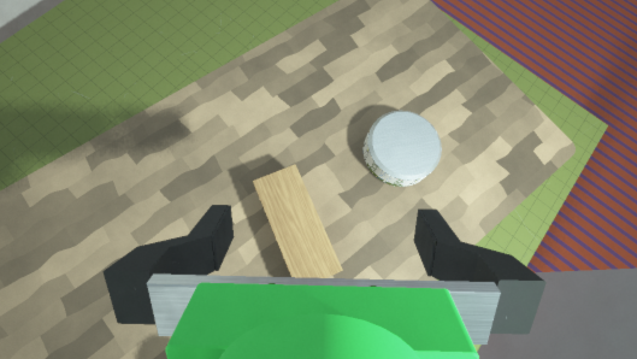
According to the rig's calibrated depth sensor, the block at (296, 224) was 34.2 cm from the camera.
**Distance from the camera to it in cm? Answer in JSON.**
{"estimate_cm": 34.2}

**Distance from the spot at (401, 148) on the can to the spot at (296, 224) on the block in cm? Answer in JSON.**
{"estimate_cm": 14.3}

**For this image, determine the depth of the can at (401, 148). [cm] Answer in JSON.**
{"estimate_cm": 38}

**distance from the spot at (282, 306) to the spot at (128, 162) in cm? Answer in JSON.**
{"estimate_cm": 35.2}

